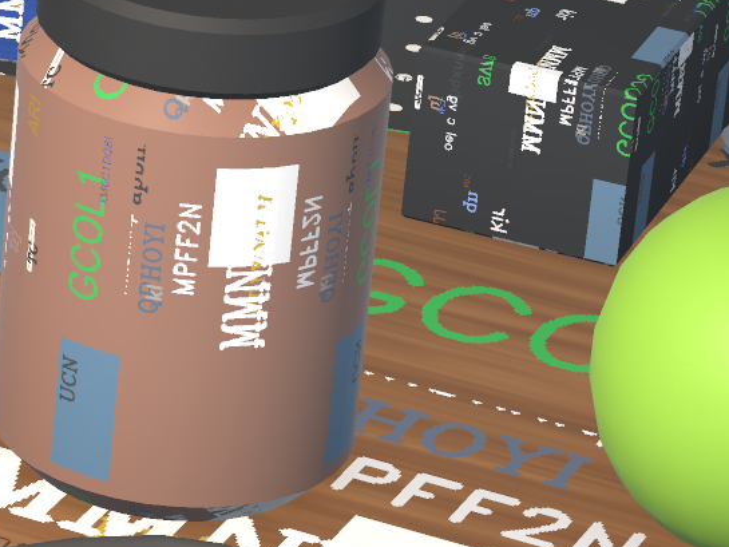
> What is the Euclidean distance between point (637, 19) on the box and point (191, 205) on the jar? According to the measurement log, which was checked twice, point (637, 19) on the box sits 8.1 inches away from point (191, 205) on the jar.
8.1 inches, as you mentioned.
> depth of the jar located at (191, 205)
That's 45.6 inches.
